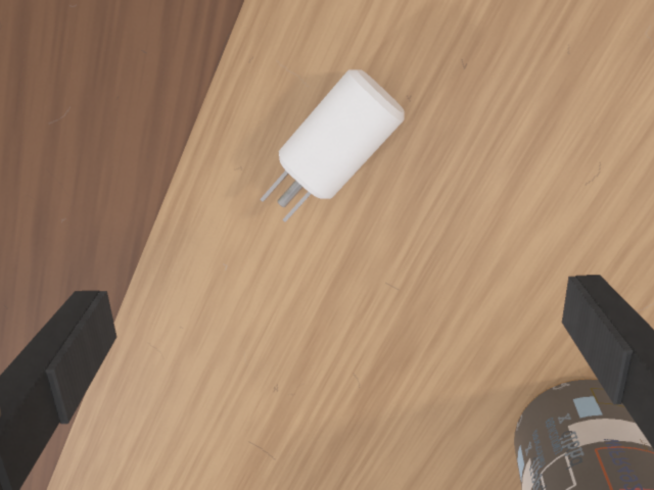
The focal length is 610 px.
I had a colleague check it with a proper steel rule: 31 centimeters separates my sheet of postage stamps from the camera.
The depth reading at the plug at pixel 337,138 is 23.8 centimeters.
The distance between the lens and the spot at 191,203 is 29.1 centimeters.
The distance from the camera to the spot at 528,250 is 26.8 centimeters.
